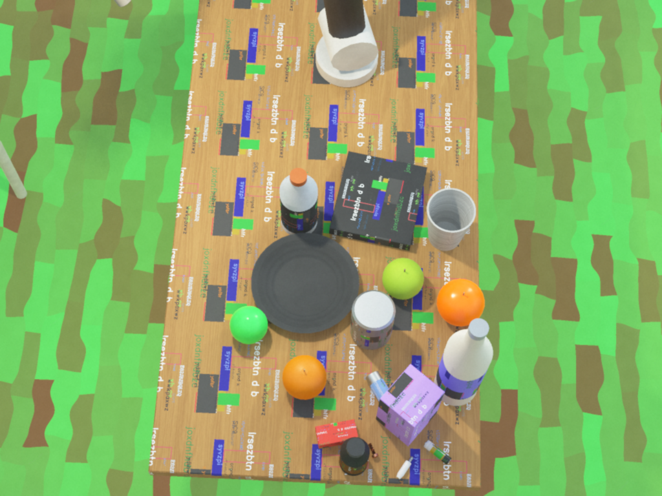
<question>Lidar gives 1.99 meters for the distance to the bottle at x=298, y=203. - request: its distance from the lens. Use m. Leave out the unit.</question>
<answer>1.99</answer>
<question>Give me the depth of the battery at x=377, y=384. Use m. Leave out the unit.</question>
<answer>1.98</answer>
